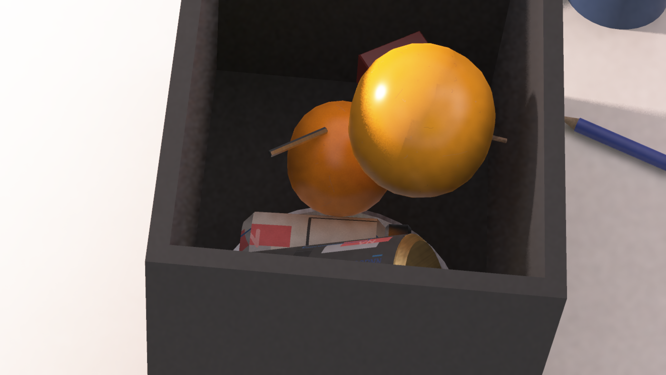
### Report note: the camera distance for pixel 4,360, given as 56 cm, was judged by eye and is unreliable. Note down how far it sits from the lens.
The camera is 110.1 cm from pixel 4,360.

